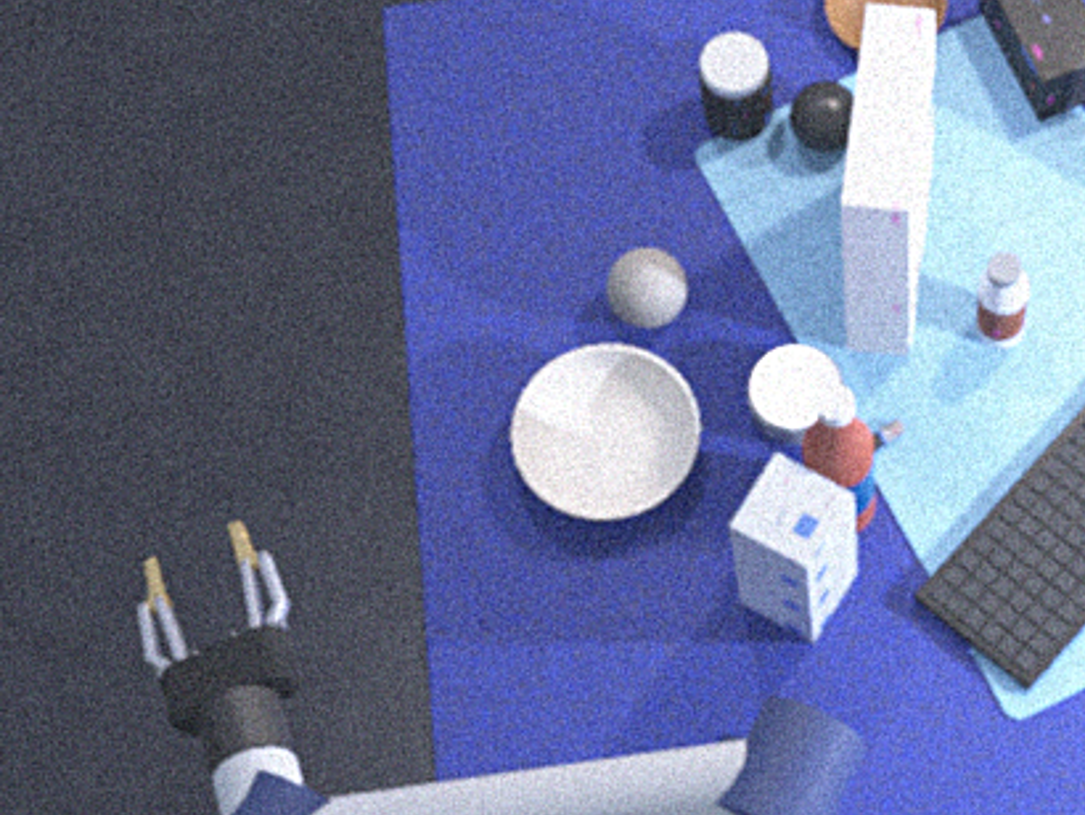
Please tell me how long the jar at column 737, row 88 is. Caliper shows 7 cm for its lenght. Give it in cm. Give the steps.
True size ~ 7.0 cm (from the question)
There's nothing to calculate: the length is 7.0 cm.
